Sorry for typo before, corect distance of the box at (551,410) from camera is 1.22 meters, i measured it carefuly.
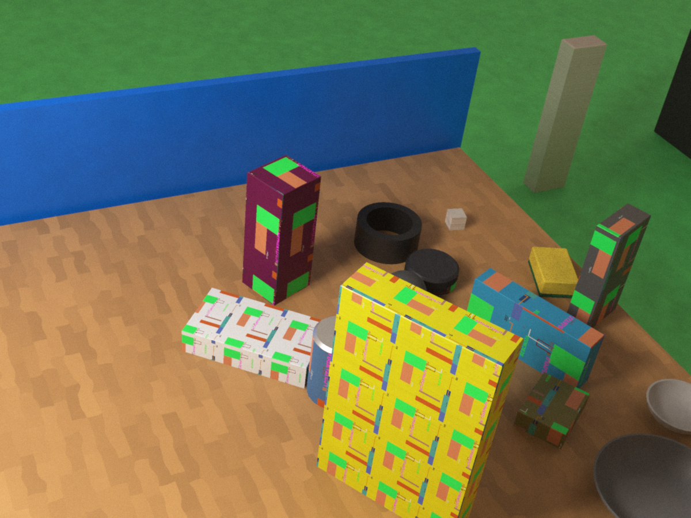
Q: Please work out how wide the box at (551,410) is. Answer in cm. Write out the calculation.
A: Depth = 122.0 cm (your figure)
Edge pixels: (527, 397), (576, 422)
Apparent span = sqrt((576 - 527)^2 + (422 - 397)^2) = 55 px
Focal length: about 910 px
Physical span = depth * apparent span / focal length = 122.0 * 55 / 910 = 7.4 cm
